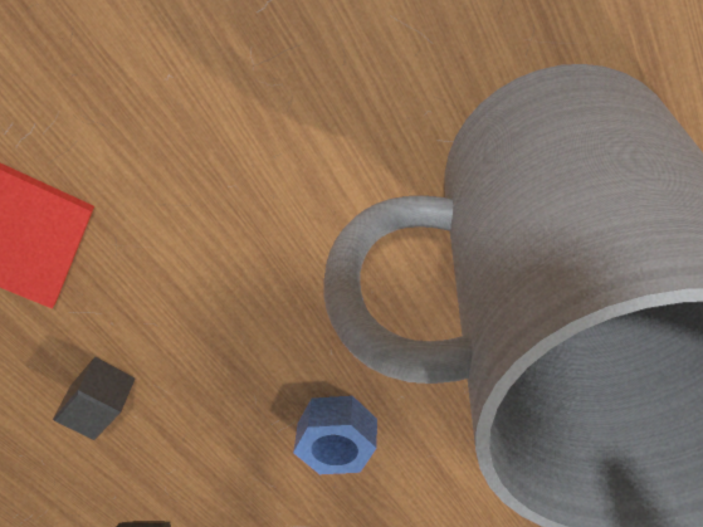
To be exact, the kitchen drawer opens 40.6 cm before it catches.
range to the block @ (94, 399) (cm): 28.2
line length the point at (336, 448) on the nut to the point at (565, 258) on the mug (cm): 20
